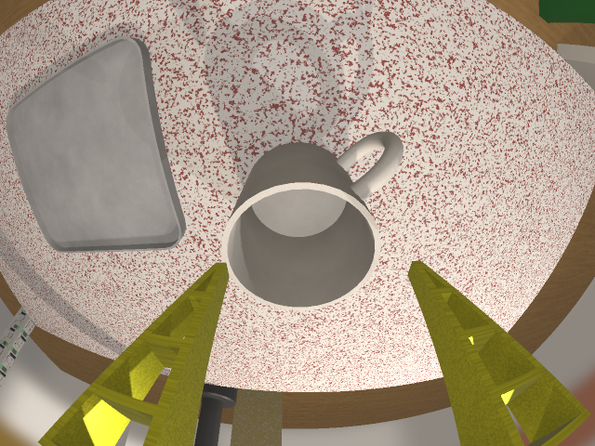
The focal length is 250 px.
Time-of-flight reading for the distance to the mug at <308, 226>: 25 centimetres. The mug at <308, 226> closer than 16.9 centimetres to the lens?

nope

